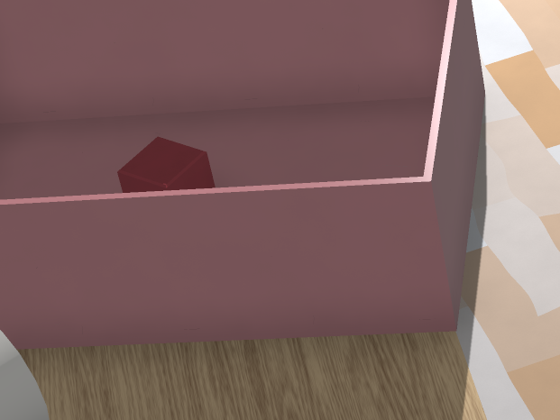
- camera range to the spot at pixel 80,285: 1.49 meters
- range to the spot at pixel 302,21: 1.65 meters
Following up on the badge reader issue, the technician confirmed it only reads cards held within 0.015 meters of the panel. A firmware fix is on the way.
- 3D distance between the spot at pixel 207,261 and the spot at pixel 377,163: 0.21 meters
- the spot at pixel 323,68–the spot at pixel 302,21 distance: 0.04 meters
